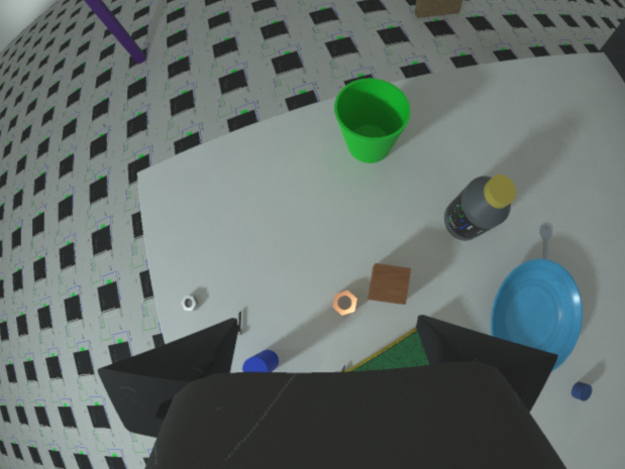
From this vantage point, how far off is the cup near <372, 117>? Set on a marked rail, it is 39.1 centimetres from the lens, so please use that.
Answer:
39.1 centimetres
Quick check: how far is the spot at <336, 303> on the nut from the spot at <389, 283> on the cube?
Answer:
6.6 centimetres
